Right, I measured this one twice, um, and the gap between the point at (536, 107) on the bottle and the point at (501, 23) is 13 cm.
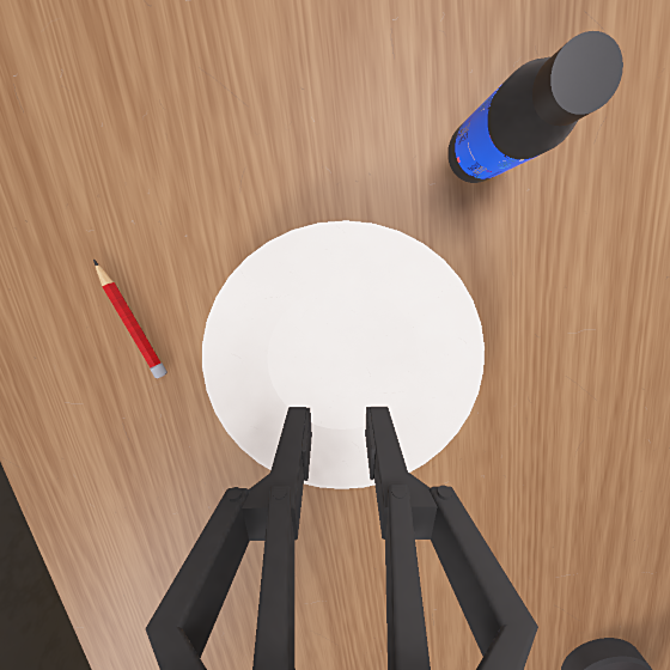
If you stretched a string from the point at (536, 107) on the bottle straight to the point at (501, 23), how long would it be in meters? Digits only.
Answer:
0.13
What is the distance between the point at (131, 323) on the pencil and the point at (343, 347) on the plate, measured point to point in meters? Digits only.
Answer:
0.173
